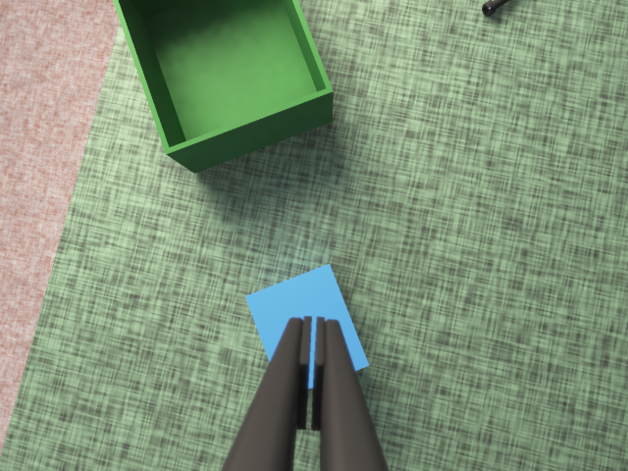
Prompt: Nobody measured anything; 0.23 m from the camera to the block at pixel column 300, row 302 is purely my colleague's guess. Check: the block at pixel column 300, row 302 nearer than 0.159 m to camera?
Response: No.

